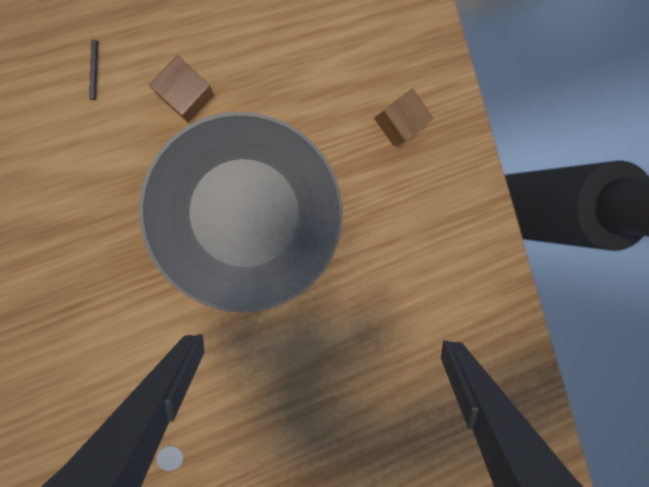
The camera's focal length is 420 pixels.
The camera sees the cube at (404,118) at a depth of 14.2 inches.
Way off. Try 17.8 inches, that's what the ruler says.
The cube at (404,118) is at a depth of 17.8 inches.
